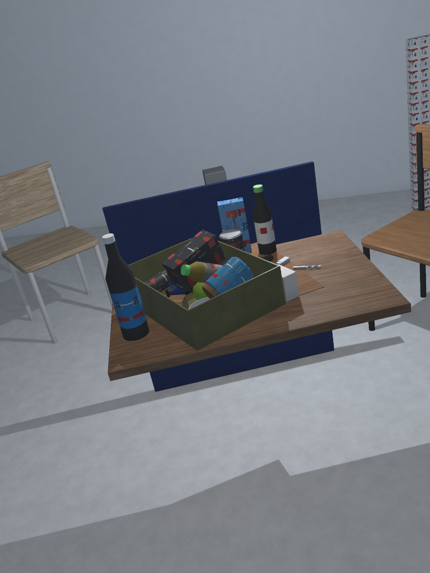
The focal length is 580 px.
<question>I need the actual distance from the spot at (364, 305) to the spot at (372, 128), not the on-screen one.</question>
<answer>Straight line: 2.83 m.</answer>
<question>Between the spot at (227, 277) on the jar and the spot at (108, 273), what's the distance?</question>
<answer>That's roughly 0.32 m.</answer>
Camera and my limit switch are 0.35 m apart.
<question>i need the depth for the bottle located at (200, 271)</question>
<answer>It's 1.59 m away.</answer>
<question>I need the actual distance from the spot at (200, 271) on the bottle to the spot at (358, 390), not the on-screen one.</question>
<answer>Around 1.07 m, point to point.</answer>
